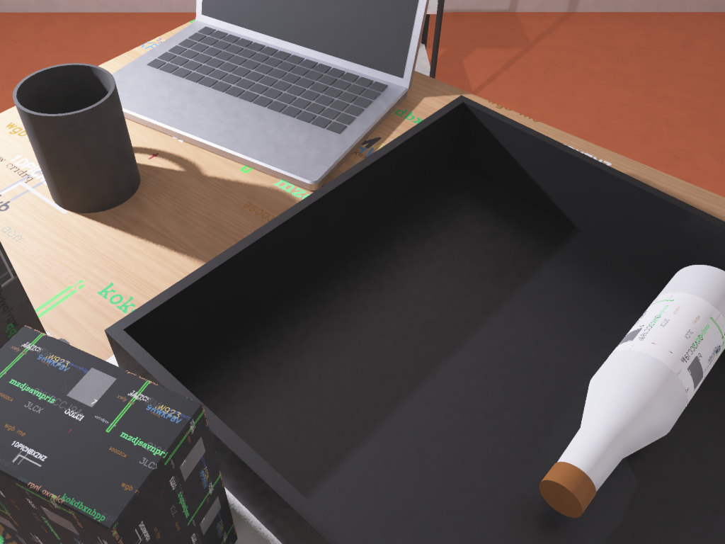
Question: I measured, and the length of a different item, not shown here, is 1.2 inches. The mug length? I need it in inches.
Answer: 5.4 inches end to end.

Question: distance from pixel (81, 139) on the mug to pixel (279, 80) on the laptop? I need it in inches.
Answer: Close to 10.7 inches.

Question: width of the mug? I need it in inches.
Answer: Something like 3.2 inches.

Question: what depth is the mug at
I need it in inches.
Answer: It's 22.8 inches away.

